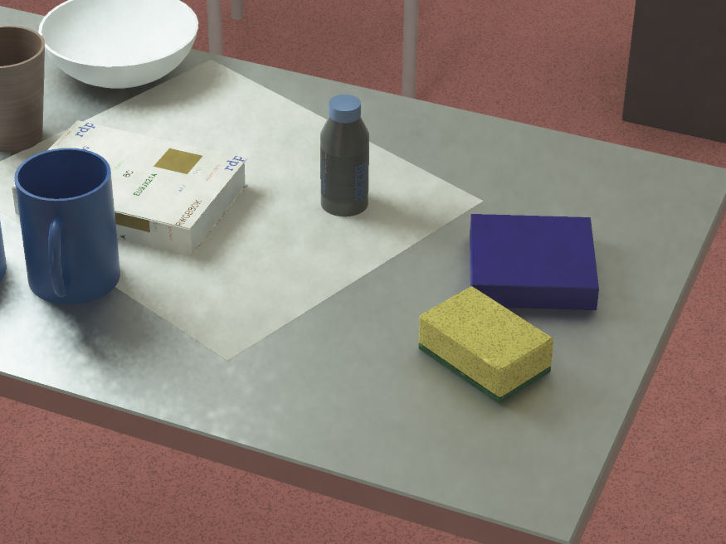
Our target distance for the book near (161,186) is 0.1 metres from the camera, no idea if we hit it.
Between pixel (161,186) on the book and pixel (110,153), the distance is 0.08 metres.
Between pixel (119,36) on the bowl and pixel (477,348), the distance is 0.68 metres.
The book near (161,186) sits 1.65 metres from the camera.
